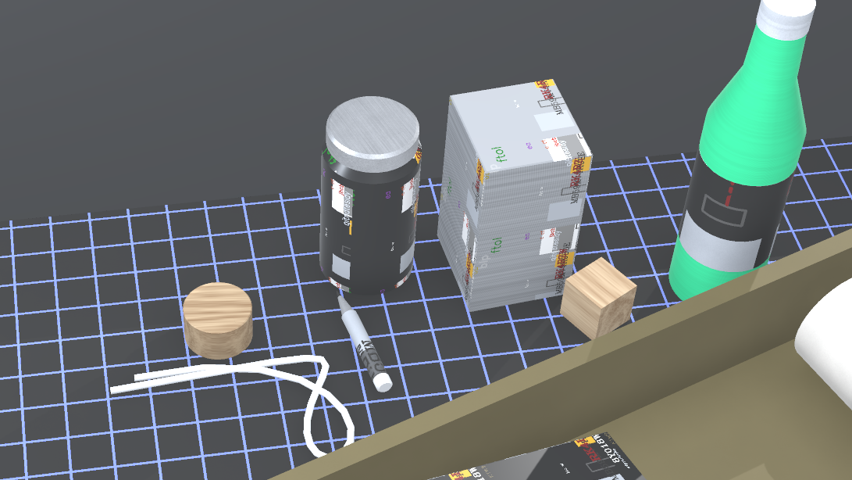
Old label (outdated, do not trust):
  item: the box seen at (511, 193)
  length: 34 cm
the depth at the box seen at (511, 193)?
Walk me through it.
Physical span ≈ 14.3 cm
Edge pixels: (504, 305), (524, 84)
Span in pixels = √((524 − 504)² + (305 − 84)²) = 222 px
Focal length ≈ 1750 px
Depth = focal length × physical span / span in pixels = 1750 × 14.3 / 222 = 112.7 cm
